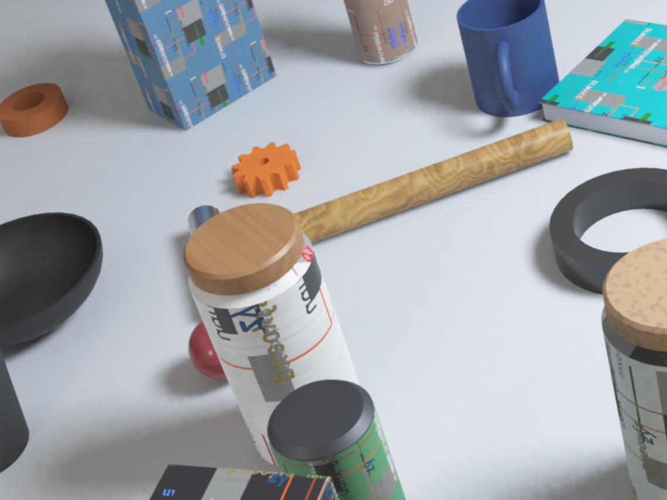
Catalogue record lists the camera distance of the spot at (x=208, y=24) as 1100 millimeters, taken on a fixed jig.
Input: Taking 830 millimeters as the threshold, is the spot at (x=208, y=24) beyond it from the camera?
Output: yes
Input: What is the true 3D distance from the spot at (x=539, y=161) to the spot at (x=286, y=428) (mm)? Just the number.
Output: 402
